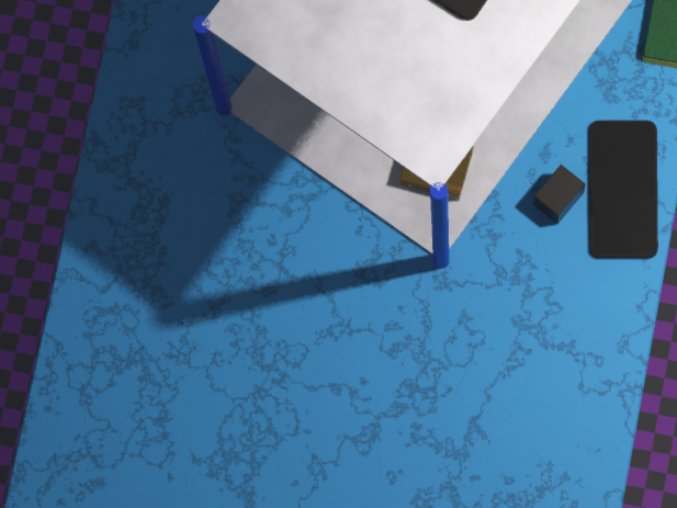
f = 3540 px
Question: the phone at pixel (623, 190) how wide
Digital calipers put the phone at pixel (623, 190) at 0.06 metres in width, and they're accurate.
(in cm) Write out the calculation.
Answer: True span ≈ 6.0 cm (as stated)
There's nothing to calculate: the width is 6.0 cm.
